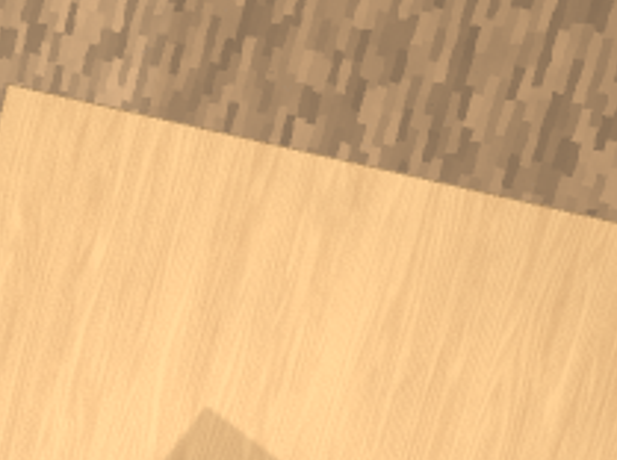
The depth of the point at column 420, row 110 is 1288 millimetres.
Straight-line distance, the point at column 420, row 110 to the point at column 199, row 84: 419 millimetres.
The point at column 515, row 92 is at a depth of 1311 millimetres.
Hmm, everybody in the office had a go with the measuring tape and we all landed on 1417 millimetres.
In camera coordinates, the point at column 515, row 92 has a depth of 1417 millimetres.
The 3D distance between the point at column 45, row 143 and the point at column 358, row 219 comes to 234 millimetres.
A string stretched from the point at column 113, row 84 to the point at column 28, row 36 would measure 220 millimetres.
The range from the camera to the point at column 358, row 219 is 462 millimetres.
